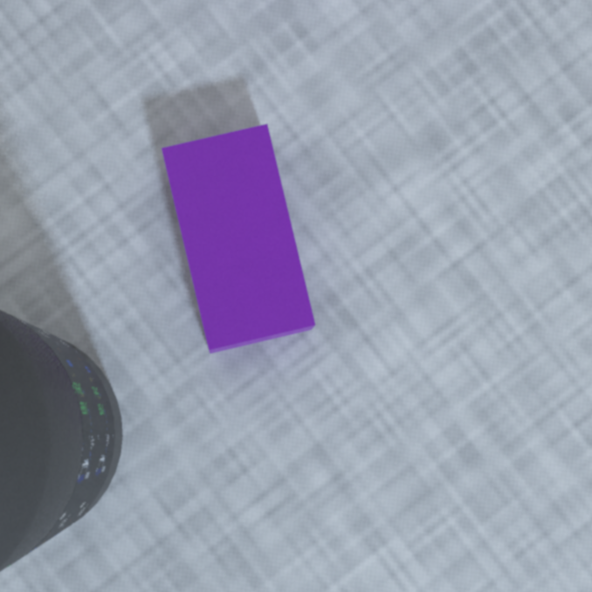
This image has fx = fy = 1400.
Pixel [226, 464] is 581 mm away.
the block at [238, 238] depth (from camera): 559 mm
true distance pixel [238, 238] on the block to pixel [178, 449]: 93 mm
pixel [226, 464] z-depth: 581 mm
